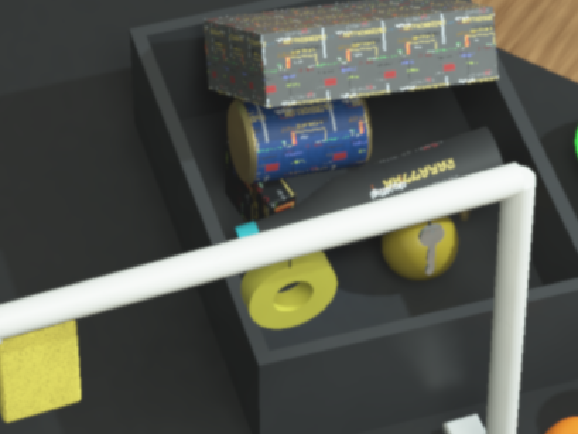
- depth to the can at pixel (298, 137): 288 cm
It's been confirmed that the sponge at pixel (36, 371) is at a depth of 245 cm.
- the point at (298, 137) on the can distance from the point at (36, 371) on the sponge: 50 cm
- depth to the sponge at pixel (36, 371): 245 cm
